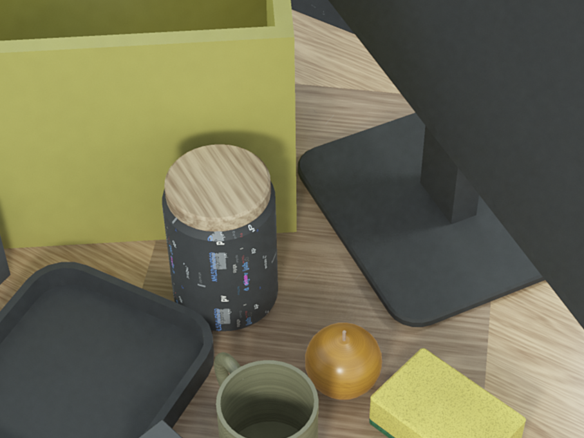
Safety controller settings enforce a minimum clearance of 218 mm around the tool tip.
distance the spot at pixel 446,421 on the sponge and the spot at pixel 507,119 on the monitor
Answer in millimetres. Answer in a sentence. That's roughly 226 mm.
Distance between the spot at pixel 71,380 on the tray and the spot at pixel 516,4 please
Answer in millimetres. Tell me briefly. Roughly 451 mm in a straight line.
